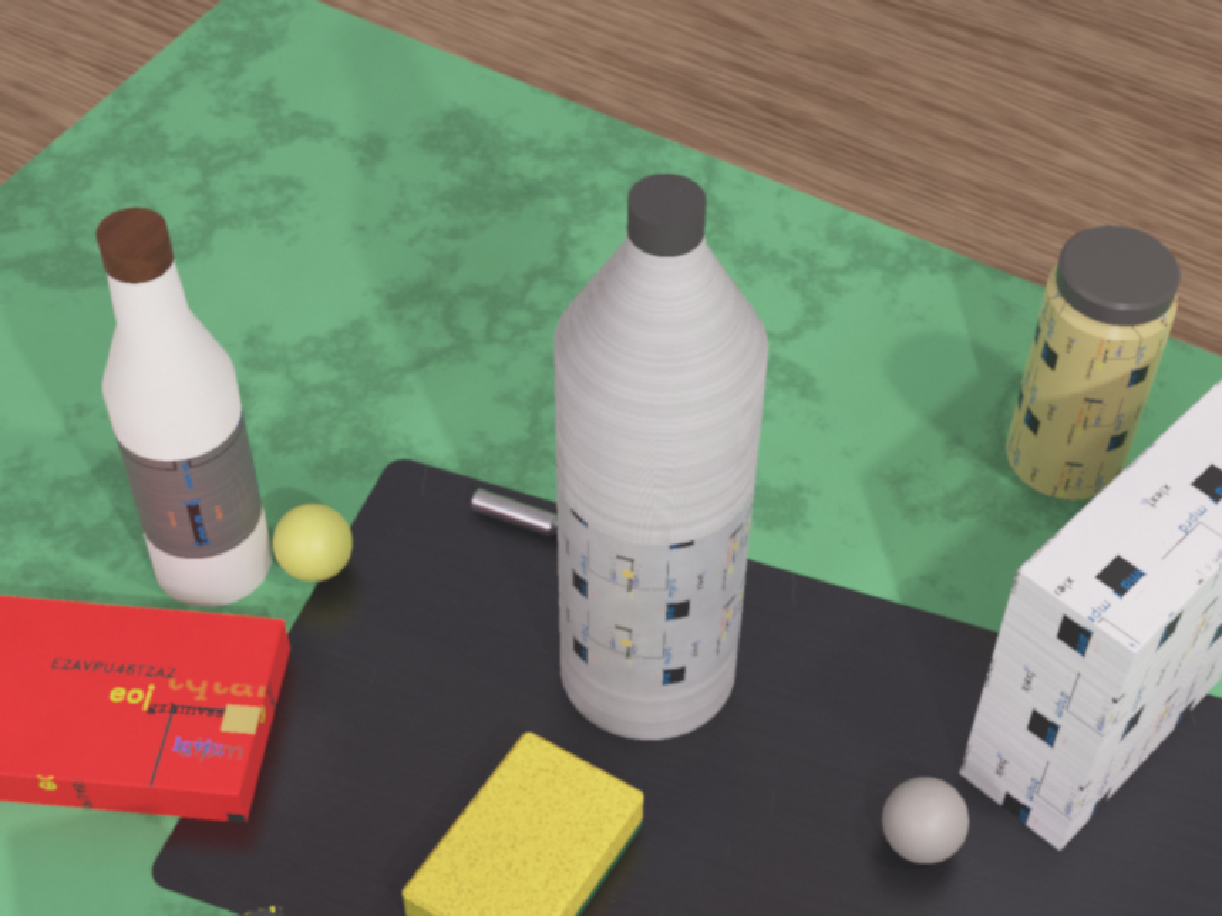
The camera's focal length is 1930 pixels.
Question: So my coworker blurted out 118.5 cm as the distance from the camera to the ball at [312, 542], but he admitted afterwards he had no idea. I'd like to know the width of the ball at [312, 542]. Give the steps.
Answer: Distance from the camera ~ 97.5 cm
Opposite edges: (285, 570), (339, 515)
Apparent size = sqrt((339 - 285)**2 + (570 - 515)**2) = 77 px
Actual size = distance from the camera * apparent size / focal length = 97.5 * 77 / 1930 = 3.9 cm
